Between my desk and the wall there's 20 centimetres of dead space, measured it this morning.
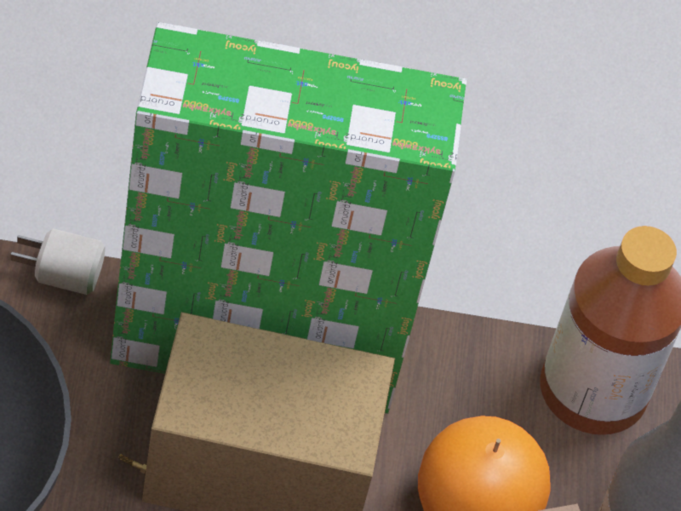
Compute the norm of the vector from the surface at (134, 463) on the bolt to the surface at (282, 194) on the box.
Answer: Looks like 20 centimetres.
